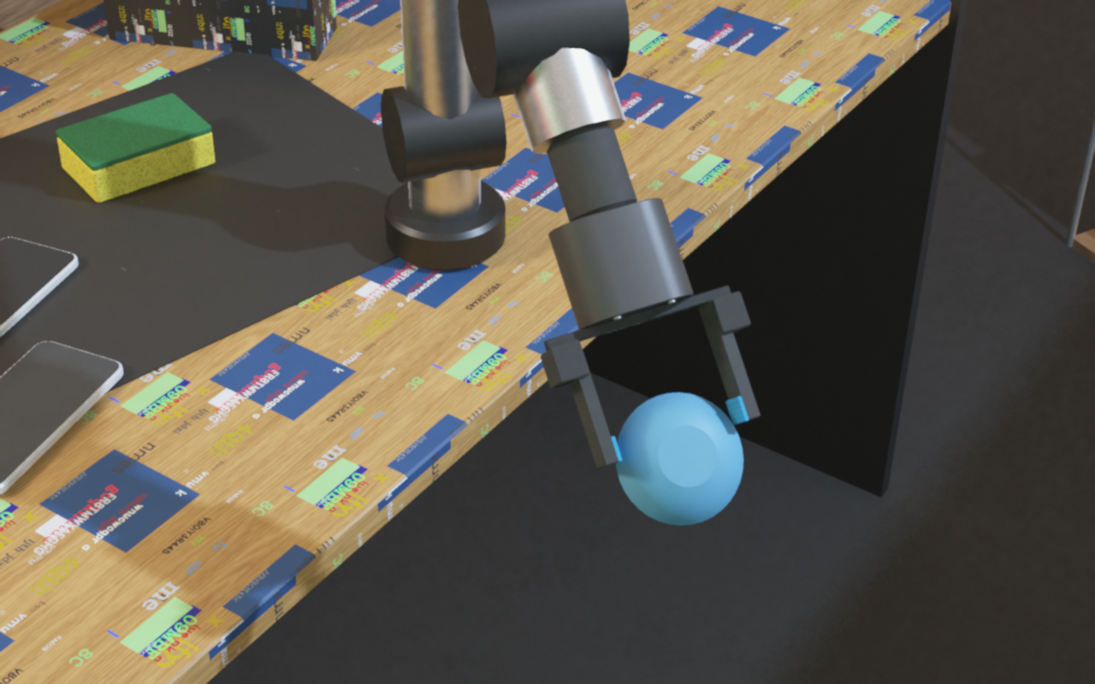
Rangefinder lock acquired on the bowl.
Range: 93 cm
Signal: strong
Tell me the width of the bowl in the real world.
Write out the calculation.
Depth ≈ 93.0 cm (your figure)
Edge pixels: (621, 456), (743, 461)
Size in the image = √((743 − 621)² + (461 − 456)²) = 122 px
Focal length ≈ 1850 px
Physical size = depth × size in the image / focal length = 93.0 × 122 / 1850 = 6.1 cm
